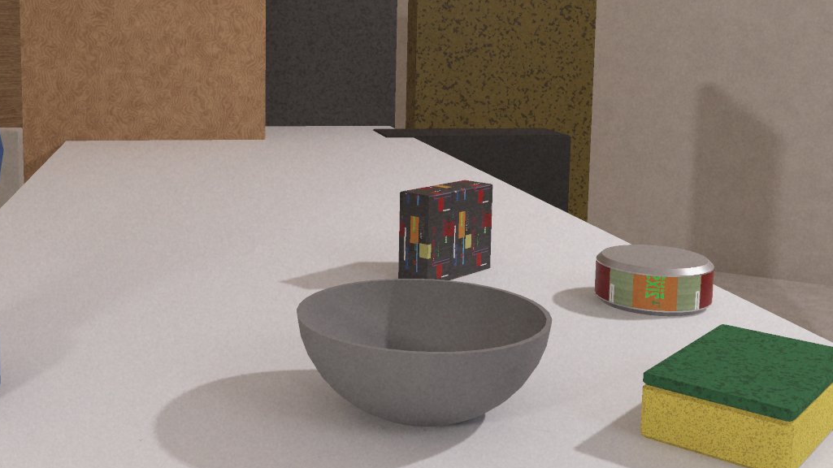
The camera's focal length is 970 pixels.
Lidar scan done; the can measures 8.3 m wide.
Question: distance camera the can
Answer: 69.1cm

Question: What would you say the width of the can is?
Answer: That 8.3 m doesn't fit this picture. I'd estimate 8.3cm.

